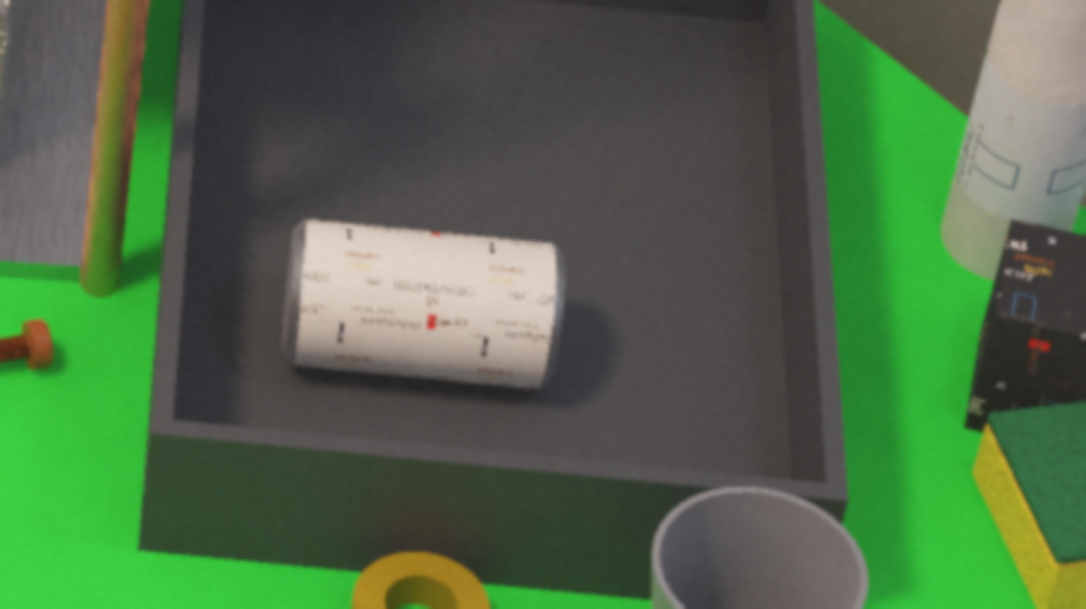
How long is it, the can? 12cm
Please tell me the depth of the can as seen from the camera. 213cm
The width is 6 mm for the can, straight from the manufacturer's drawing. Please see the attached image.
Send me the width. About 6cm, going by the photo. Is 6 mm a typo?
